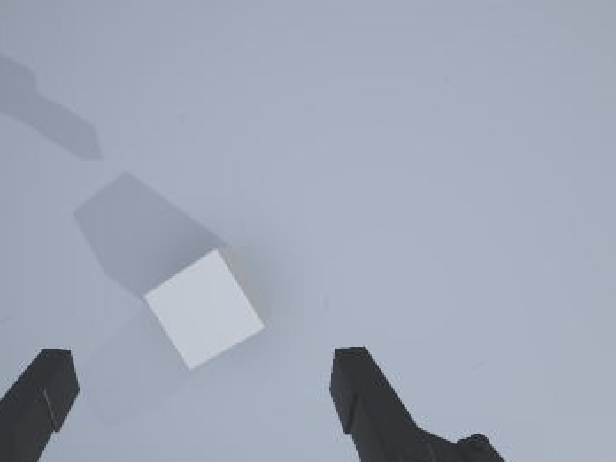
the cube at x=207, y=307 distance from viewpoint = 6.5 inches
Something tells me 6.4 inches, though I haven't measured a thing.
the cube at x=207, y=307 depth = 6.5 inches
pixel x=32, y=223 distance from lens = 8 inches
